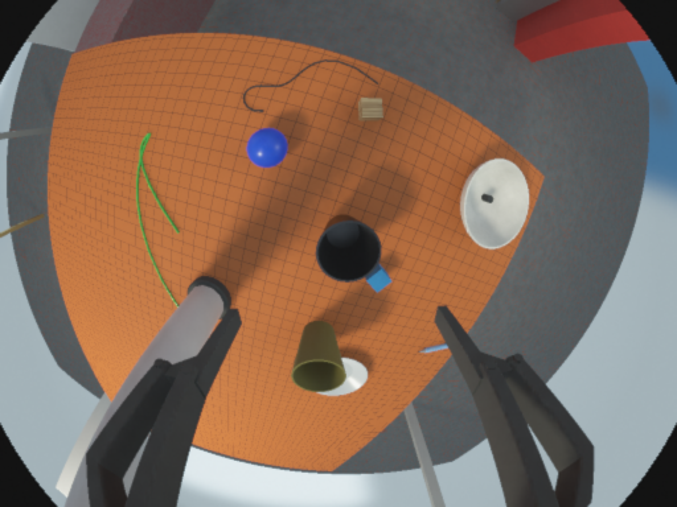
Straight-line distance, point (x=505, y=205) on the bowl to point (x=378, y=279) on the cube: 28.4 cm.
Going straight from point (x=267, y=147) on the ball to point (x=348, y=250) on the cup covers 19.7 cm.
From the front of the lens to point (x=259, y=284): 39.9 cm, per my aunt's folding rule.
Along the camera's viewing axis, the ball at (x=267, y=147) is 26.6 cm out.
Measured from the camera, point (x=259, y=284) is 39.9 cm away.
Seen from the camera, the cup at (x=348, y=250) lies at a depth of 37.2 cm.
